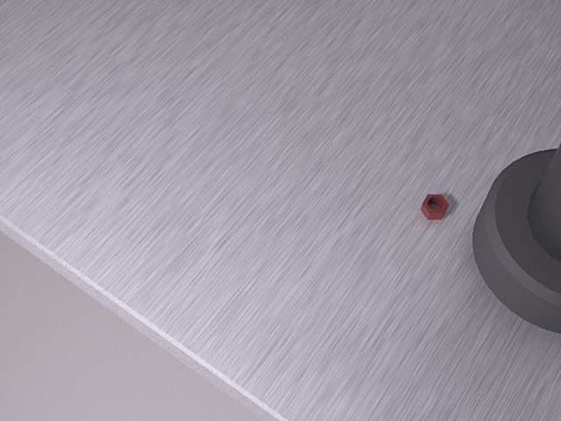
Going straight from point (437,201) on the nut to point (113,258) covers 18 cm.
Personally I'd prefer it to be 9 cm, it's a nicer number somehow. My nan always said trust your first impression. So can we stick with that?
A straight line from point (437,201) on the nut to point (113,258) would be 18 cm long.
